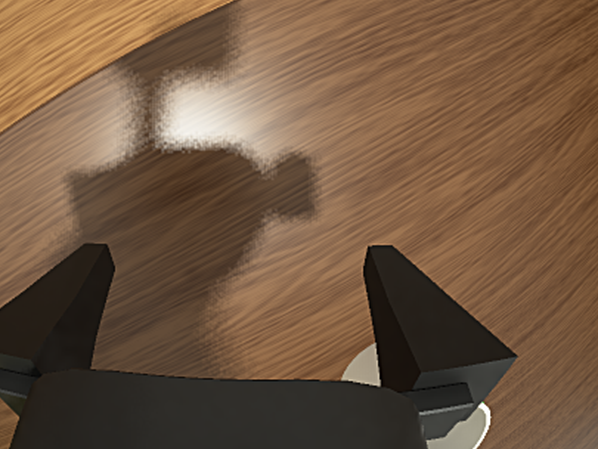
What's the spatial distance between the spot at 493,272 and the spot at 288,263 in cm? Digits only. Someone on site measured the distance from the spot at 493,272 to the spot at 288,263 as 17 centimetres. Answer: 17
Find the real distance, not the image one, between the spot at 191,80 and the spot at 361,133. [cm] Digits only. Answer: 10.1
